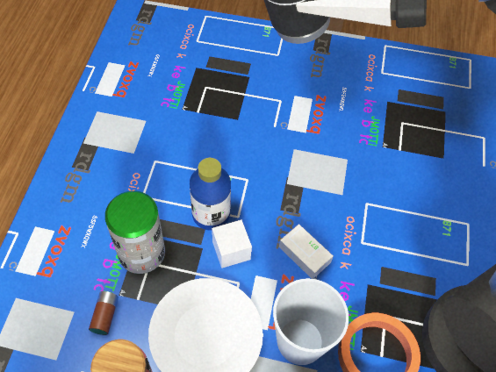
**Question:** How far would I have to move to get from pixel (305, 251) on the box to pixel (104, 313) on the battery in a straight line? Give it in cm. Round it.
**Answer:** 28

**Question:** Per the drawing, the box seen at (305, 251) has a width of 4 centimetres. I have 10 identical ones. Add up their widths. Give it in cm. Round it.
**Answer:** 40

